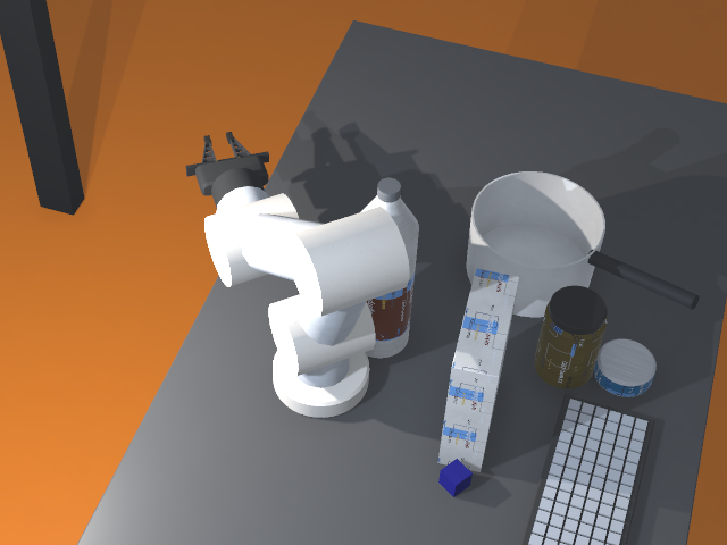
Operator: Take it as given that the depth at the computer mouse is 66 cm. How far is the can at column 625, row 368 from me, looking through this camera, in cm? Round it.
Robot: 178
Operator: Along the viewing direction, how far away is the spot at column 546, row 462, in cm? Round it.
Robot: 169
